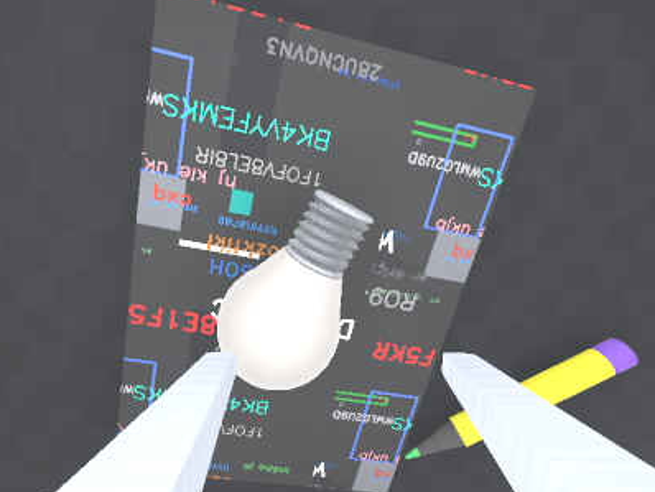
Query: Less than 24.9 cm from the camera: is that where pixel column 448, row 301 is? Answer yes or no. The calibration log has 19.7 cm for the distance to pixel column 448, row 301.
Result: Yes
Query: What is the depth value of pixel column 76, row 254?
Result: About 17.7 cm
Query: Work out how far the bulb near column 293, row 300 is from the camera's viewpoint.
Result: About 13 cm
